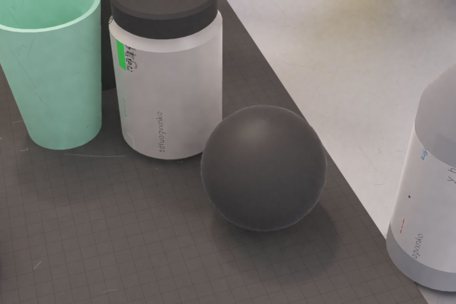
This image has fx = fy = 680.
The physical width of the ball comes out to 6 cm.
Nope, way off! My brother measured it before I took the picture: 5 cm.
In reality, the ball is 5 cm wide.
